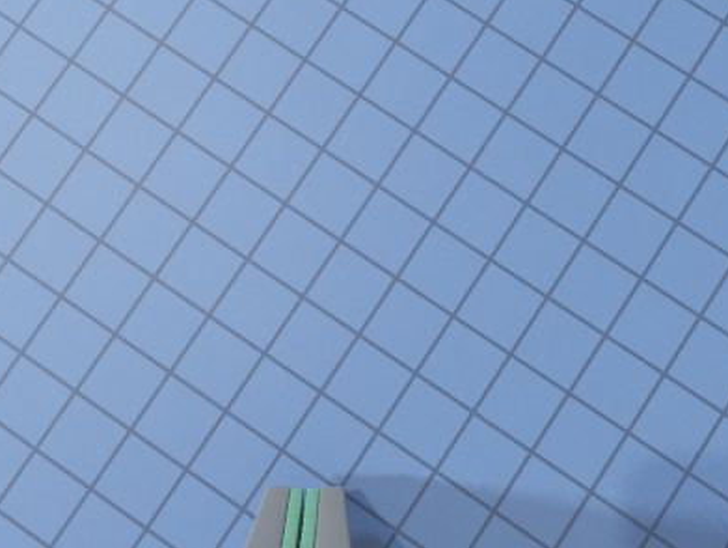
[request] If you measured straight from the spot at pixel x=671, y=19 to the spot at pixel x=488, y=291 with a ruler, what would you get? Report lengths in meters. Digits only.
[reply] 0.062
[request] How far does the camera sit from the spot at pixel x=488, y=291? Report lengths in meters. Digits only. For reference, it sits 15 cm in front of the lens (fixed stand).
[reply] 0.15
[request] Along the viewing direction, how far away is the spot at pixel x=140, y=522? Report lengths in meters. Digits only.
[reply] 0.149
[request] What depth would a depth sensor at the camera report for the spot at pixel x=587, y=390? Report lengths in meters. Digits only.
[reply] 0.149
